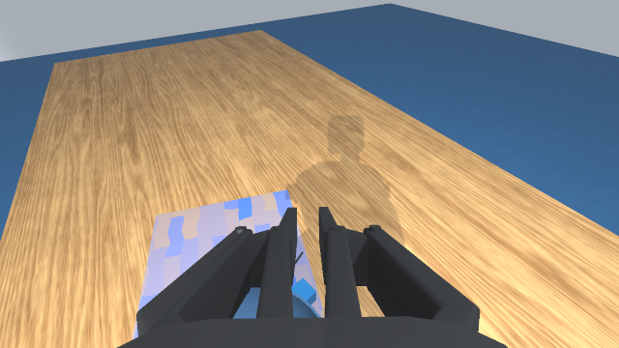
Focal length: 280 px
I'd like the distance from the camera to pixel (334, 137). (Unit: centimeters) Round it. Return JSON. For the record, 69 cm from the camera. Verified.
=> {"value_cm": 69}
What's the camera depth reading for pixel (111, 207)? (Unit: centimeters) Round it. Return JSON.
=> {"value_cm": 52}
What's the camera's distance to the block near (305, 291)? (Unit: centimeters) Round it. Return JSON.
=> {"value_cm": 37}
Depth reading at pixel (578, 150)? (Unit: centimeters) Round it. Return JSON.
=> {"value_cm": 179}
